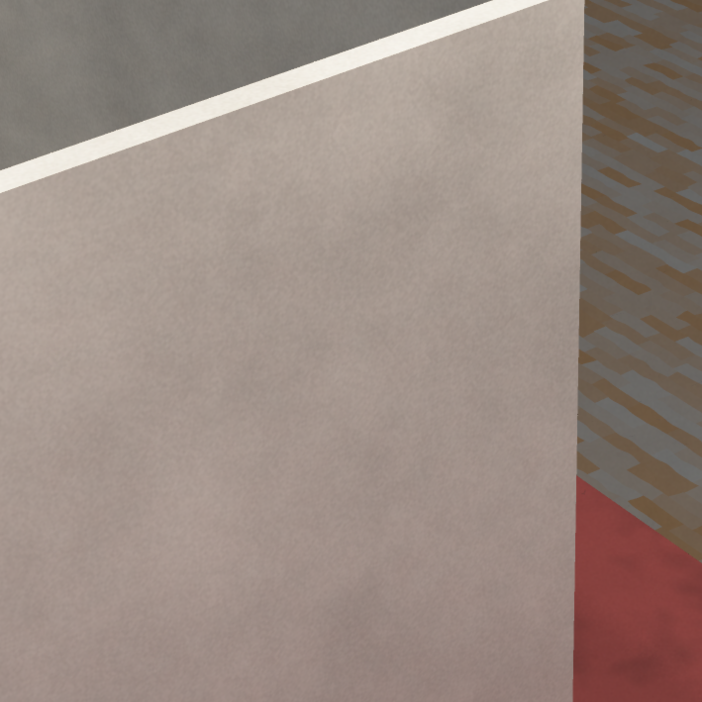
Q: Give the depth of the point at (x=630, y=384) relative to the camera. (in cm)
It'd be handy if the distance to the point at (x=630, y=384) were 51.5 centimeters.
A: 234.3 centimetres
